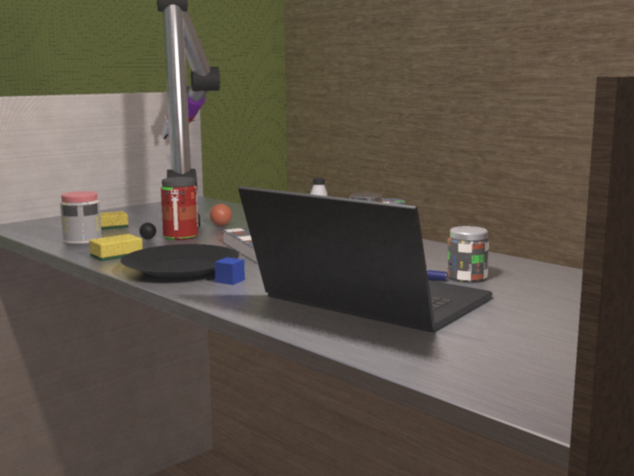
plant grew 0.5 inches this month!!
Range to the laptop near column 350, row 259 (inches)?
46.6
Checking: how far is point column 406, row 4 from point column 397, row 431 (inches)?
115.1
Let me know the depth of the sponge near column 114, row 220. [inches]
76.1
